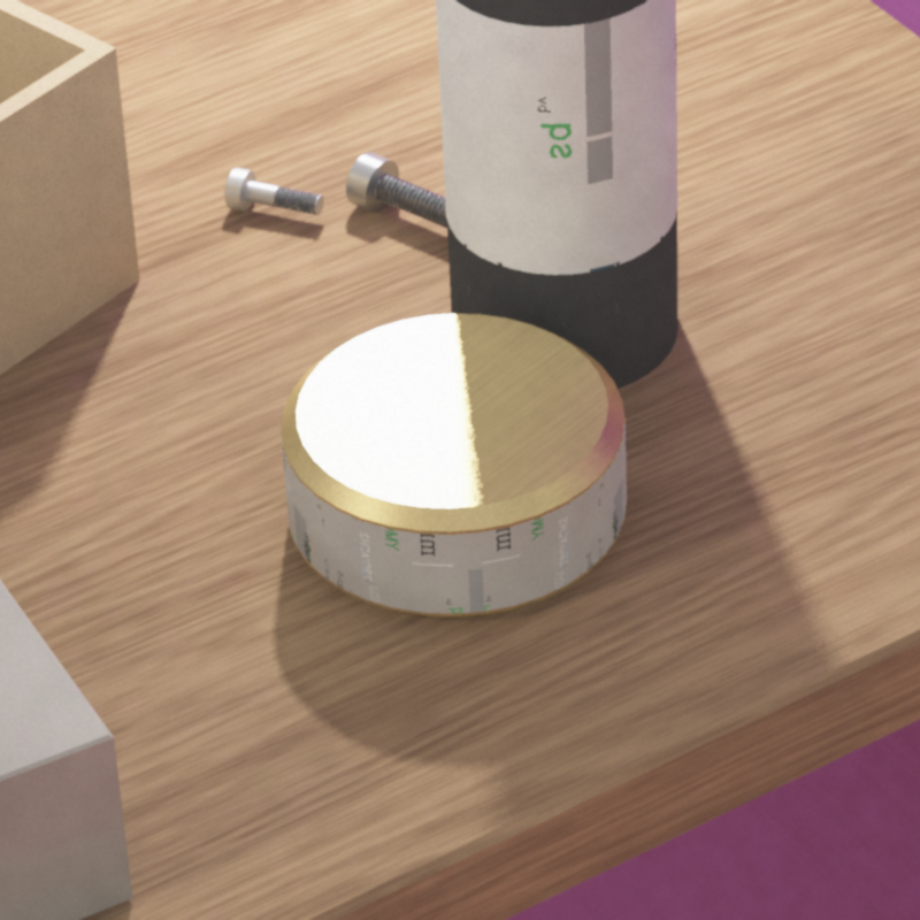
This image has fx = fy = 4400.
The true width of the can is 0.083 metres.
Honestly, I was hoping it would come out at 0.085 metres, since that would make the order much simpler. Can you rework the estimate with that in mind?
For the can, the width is 0.083 metres.
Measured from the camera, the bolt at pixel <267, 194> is 1.204 metres away.
